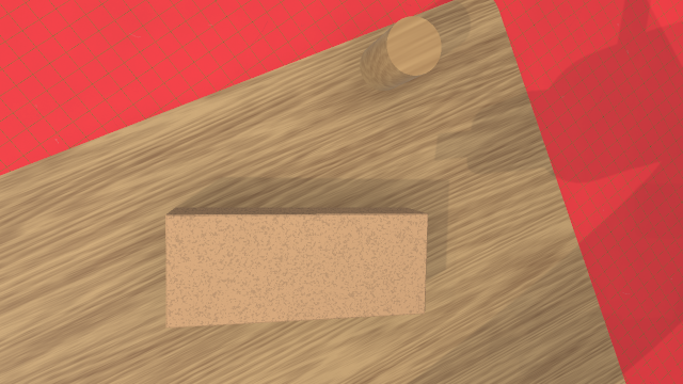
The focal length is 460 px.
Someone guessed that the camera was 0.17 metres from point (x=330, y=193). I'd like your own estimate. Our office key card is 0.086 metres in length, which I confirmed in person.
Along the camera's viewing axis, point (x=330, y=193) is 0.298 metres out.
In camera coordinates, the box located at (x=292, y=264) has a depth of 0.256 metres.
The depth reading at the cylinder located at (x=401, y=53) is 0.244 metres.
